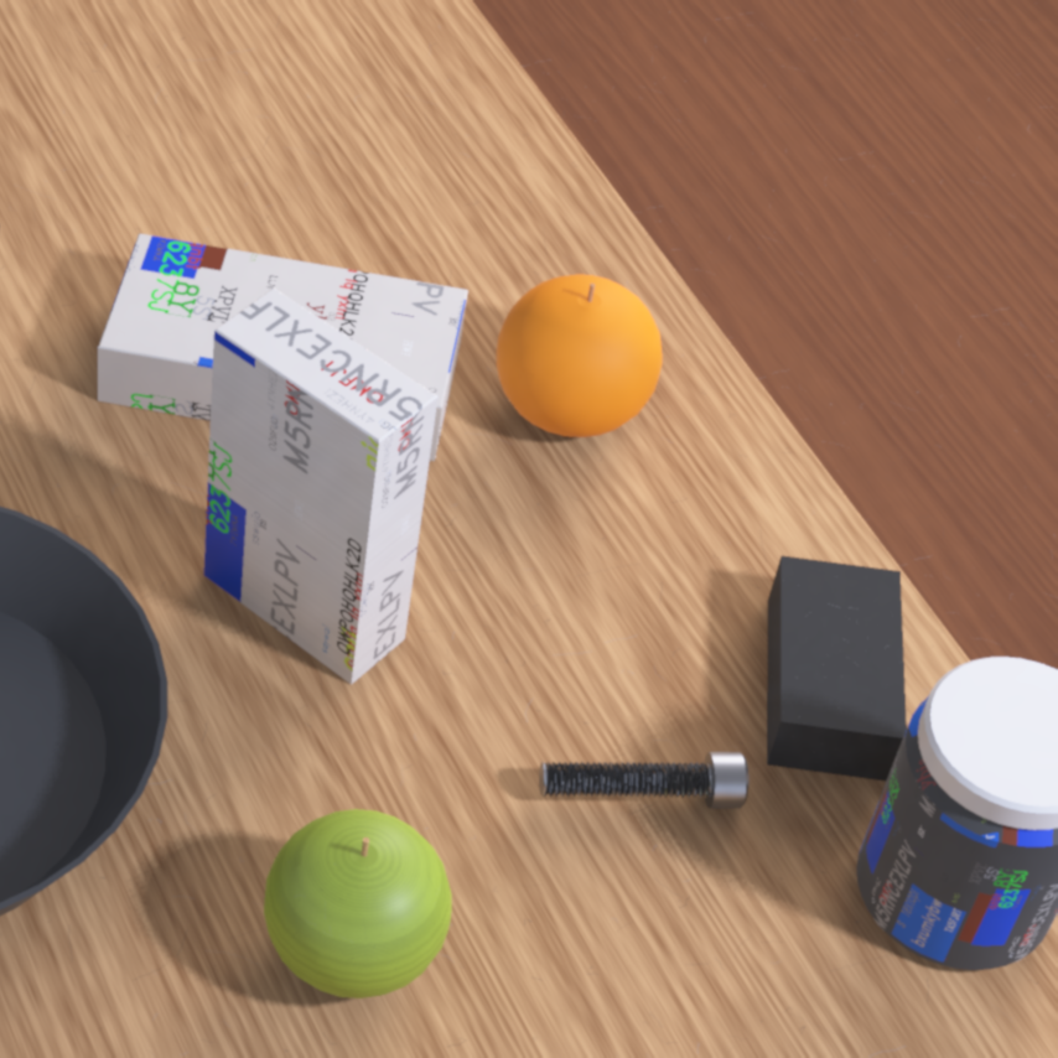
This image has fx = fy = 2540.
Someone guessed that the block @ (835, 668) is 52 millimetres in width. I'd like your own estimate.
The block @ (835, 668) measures 61 millimetres across.
